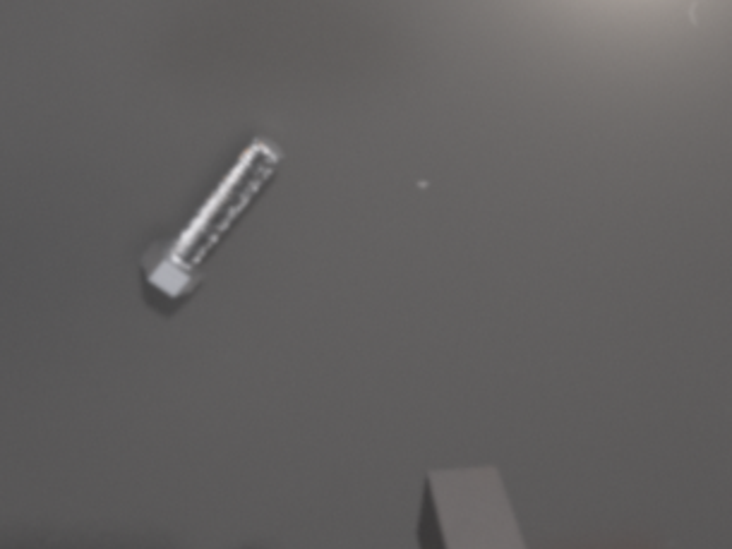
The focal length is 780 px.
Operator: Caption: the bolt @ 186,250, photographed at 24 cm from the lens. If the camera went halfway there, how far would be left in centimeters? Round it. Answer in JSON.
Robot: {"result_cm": 12}
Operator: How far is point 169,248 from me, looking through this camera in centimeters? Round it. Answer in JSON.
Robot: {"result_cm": 24}
